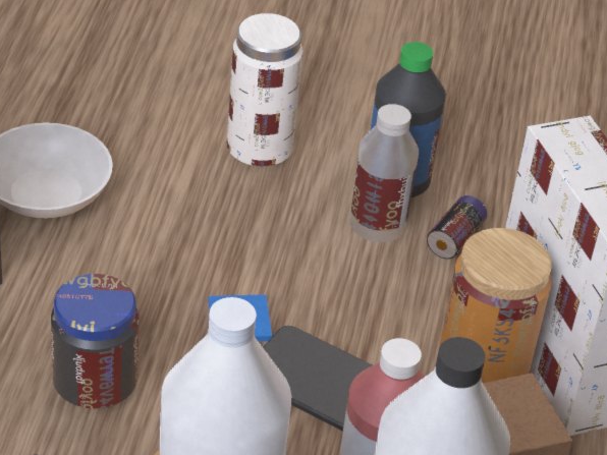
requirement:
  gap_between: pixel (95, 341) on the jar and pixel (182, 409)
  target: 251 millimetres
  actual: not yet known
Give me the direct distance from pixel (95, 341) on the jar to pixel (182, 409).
275 millimetres

